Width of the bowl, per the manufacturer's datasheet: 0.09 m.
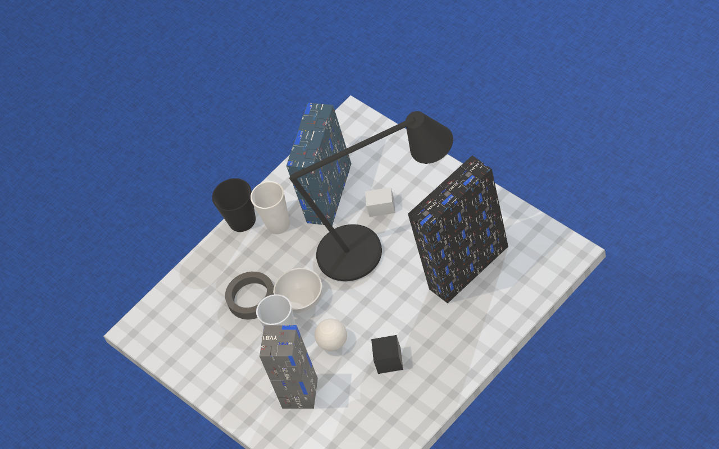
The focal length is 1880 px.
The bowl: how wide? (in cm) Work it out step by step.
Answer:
True size ≈ 9.0 cm, as given
Answer: 9.0 cm
